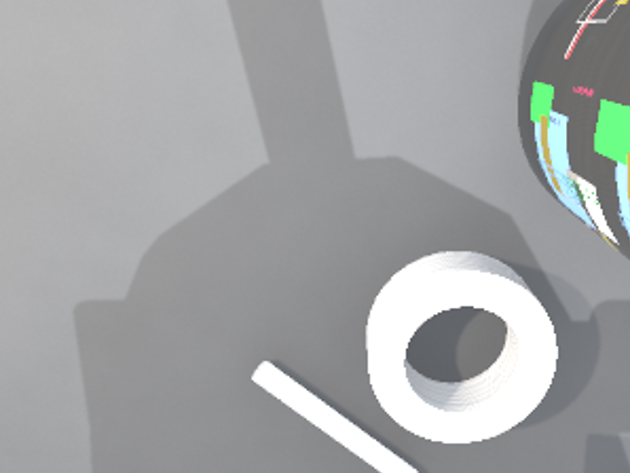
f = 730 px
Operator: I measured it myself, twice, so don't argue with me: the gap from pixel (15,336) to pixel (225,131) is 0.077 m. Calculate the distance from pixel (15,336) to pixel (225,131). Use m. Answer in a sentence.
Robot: Measured point to point, pixel (15,336) and pixel (225,131) are 0.077 m apart.
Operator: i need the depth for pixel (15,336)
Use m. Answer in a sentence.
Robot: Pixel (15,336) is at a depth of 0.192 m.
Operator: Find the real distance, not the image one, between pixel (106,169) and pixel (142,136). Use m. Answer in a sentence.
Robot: The straight-line distance between pixel (106,169) and pixel (142,136) is 0.012 m.
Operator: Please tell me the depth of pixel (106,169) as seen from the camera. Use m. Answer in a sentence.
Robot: The camera is separated from pixel (106,169) by 0.18 m.
